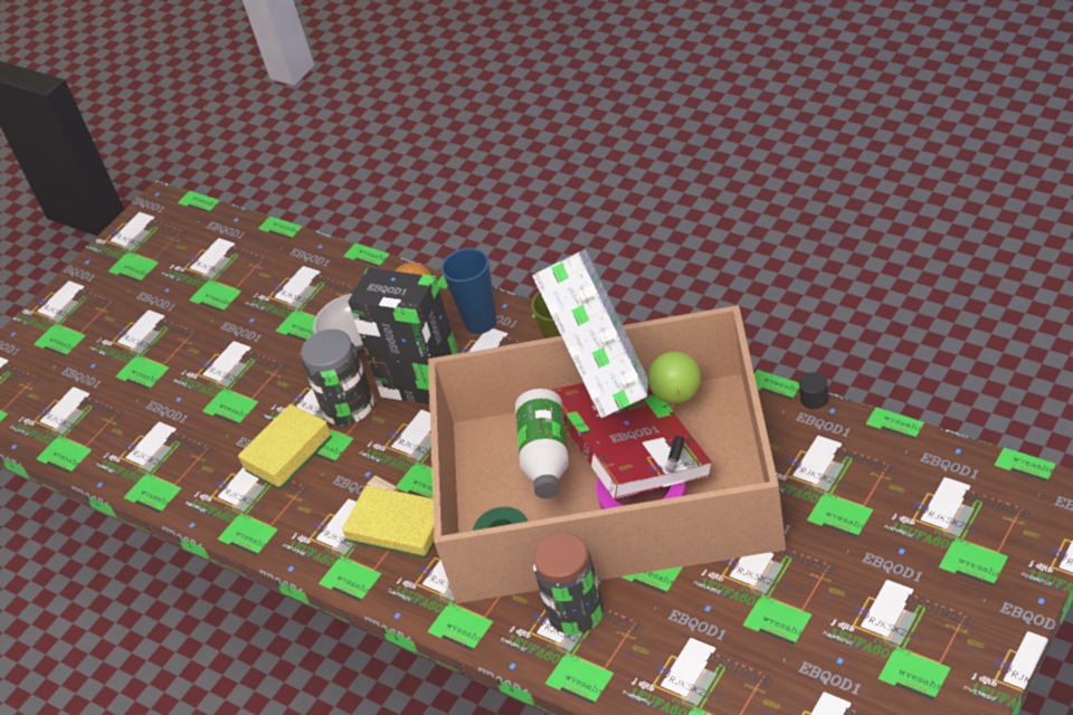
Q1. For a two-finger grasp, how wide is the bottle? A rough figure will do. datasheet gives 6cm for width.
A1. 6cm.

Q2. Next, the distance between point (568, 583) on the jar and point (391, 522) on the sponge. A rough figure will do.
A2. 32cm.

